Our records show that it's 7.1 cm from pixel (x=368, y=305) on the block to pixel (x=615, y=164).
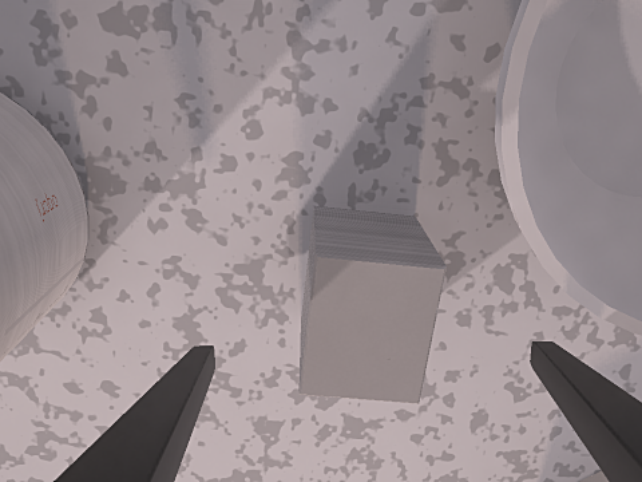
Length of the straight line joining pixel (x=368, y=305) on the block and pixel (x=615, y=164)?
Straight line: 7.1 cm.
